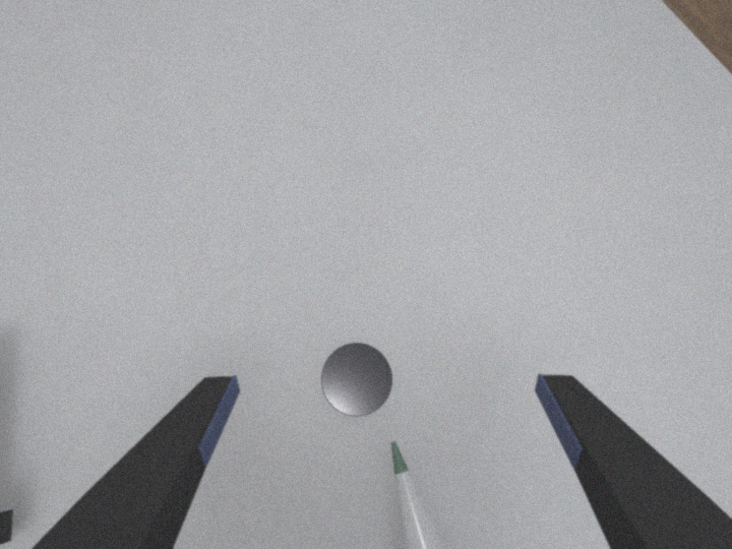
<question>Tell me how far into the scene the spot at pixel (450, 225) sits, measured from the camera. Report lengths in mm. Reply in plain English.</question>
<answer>About 166 mm from the camera.</answer>
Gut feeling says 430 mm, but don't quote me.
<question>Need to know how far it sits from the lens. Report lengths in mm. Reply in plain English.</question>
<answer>Roughly 166 mm from the viewpoint.</answer>
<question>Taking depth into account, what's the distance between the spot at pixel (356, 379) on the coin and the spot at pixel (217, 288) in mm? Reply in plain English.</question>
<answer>Roughly 62 mm in a straight line.</answer>
